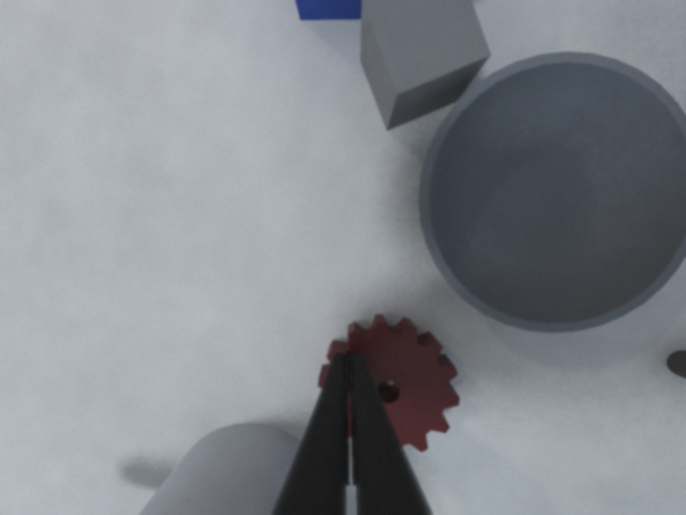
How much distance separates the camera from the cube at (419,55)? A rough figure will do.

3 in

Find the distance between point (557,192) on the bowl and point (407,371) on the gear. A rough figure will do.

3 in

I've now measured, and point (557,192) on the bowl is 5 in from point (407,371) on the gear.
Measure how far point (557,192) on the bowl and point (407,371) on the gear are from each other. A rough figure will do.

5 in

